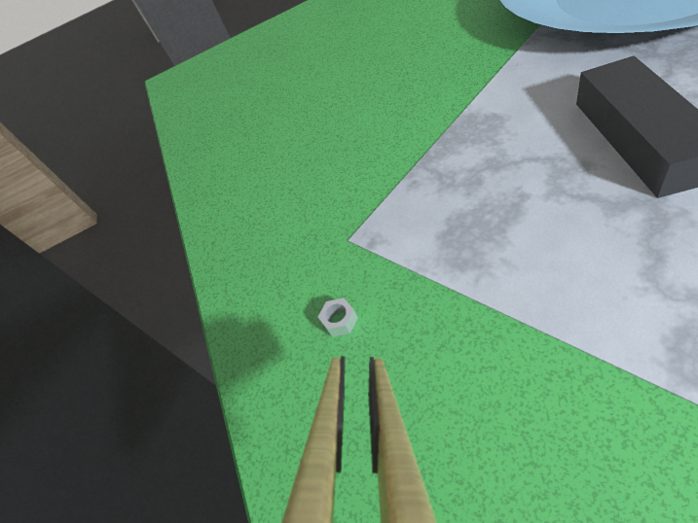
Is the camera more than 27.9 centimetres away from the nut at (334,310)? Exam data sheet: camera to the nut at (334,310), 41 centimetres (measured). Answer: yes
